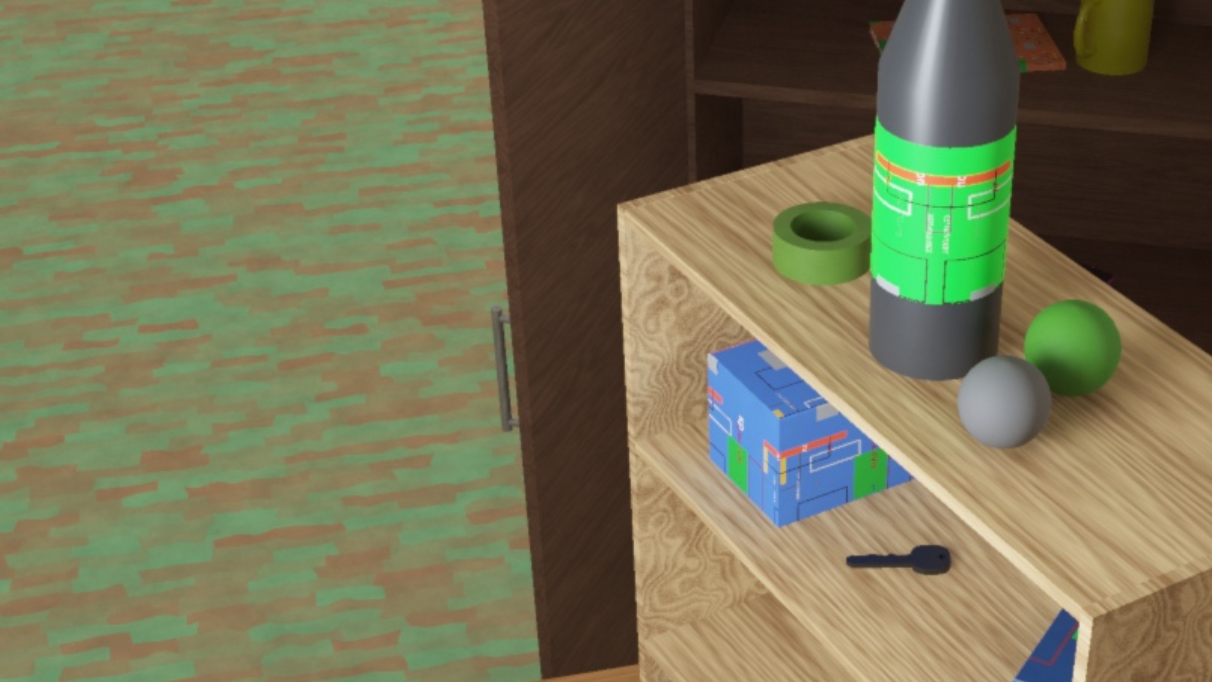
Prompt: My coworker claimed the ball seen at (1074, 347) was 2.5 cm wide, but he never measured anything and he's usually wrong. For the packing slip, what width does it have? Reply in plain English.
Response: I'd estimate 3.7 cm.

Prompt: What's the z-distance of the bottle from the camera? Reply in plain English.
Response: The camera is 84.2 cm from the bottle.

